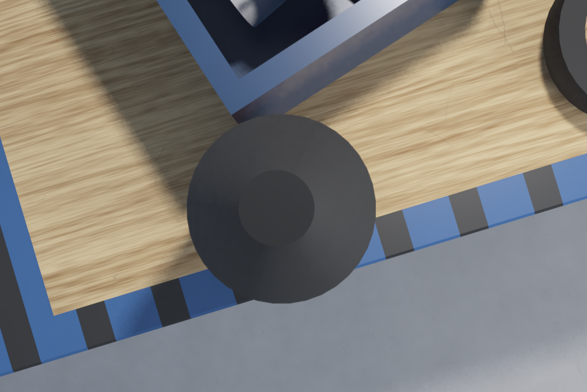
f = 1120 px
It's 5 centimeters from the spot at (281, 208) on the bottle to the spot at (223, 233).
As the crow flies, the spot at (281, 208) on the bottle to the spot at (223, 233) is 5 centimeters.
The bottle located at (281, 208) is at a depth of 41 centimeters.
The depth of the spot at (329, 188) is 45 centimeters.
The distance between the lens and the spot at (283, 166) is 44 centimeters.
